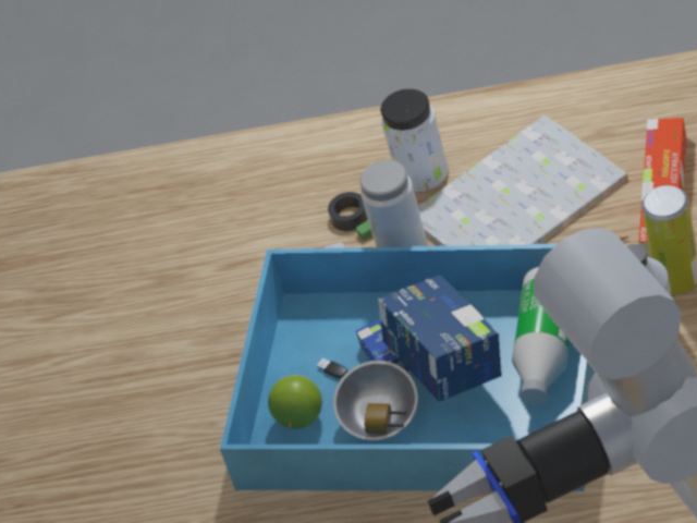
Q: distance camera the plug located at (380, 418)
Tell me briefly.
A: Somewhere near 3.3 meters.
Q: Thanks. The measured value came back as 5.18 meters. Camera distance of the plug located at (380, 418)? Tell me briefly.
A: 5.18 meters, going by the figure you gave.
